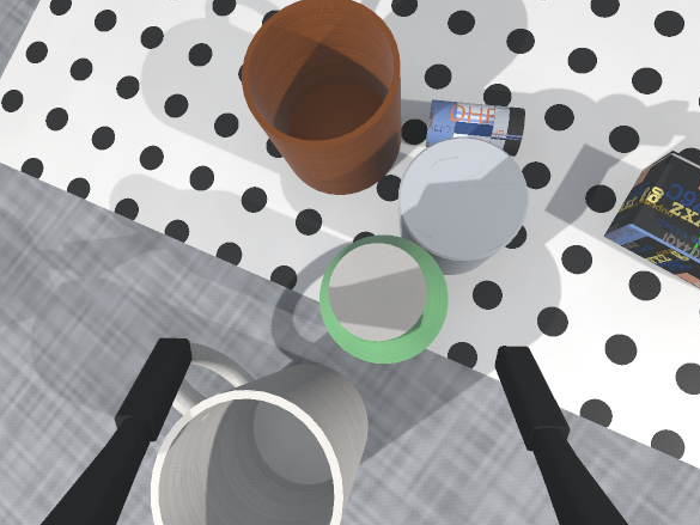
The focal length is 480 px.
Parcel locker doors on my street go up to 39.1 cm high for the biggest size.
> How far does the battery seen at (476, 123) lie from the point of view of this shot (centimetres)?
25.8
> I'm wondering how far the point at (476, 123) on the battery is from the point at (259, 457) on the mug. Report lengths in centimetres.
21.7
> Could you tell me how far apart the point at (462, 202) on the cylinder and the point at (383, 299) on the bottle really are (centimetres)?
8.7
